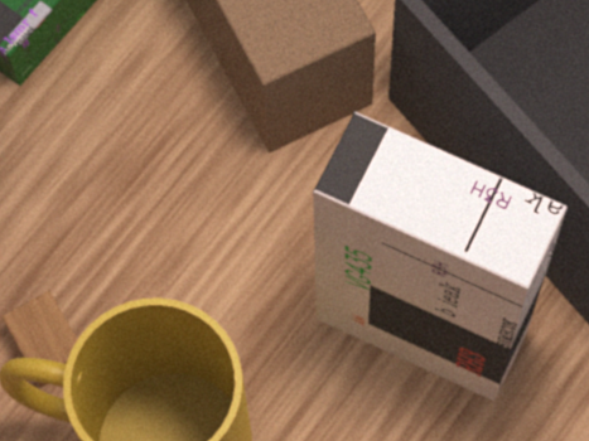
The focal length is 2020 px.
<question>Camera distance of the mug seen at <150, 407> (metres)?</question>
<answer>0.954 meters</answer>
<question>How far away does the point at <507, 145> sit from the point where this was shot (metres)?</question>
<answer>0.9 meters</answer>
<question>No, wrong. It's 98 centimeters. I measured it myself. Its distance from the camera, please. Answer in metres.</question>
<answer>0.98 meters</answer>
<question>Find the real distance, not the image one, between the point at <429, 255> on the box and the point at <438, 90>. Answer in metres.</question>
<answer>0.158 meters</answer>
